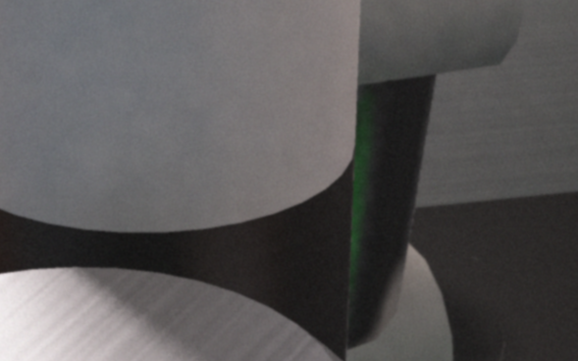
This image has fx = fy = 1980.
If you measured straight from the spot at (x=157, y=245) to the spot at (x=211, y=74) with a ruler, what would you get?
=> About 2.5 centimetres
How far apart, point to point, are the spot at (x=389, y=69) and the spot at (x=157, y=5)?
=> About 66.3 centimetres
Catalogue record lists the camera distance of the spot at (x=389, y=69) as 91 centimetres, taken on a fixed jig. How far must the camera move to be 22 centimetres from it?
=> 69 centimetres
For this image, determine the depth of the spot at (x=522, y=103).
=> About 161.3 centimetres
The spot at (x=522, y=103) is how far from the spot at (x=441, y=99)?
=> About 7.1 centimetres
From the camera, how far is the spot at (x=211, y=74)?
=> About 25 centimetres
